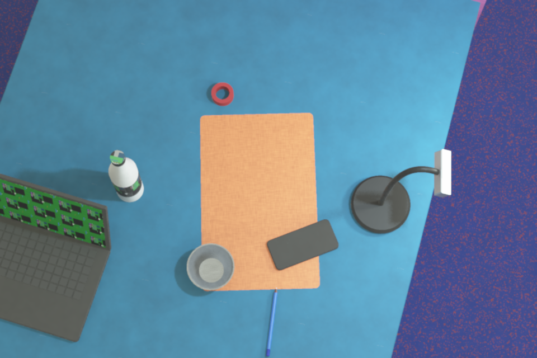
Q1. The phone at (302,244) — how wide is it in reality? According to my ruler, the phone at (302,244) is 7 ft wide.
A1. 7 ft can't be right. It looks like about 0.2 ft.

